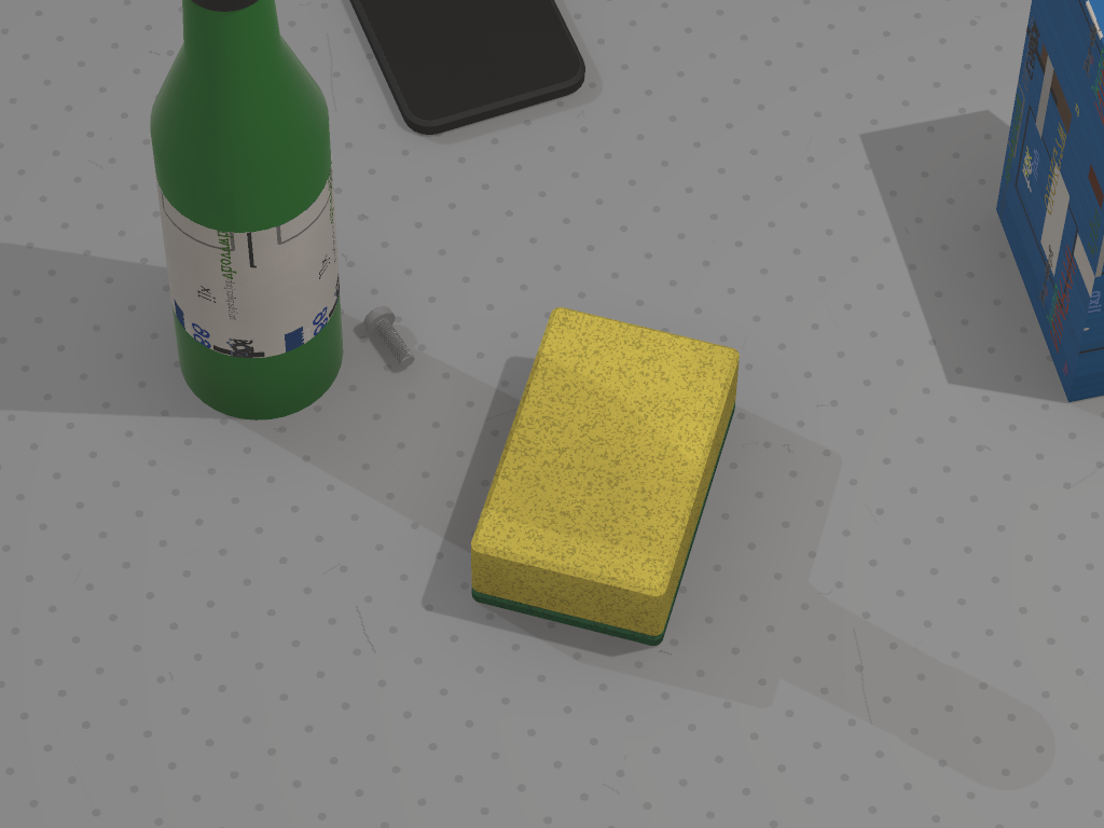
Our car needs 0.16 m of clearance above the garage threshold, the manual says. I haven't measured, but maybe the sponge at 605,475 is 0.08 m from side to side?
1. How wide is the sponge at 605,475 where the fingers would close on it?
About 0.07 m.
